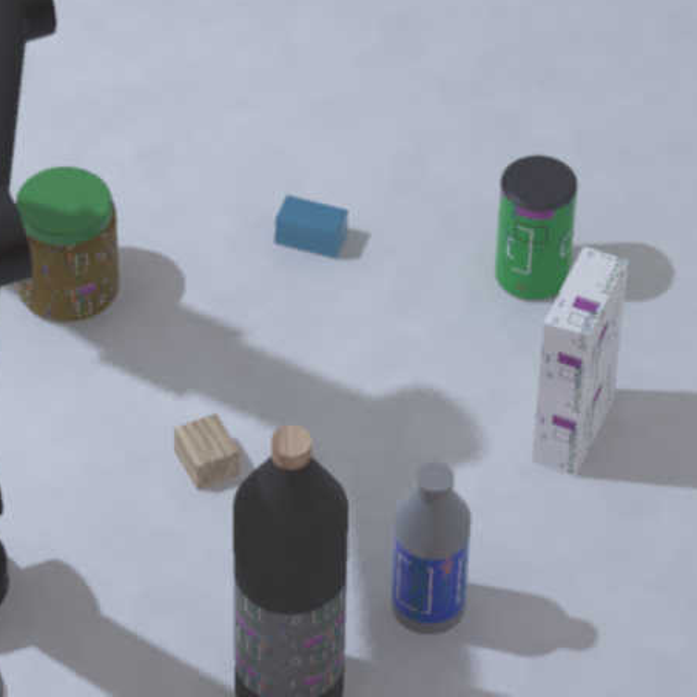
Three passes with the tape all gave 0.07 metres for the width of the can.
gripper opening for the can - 0.07 metres
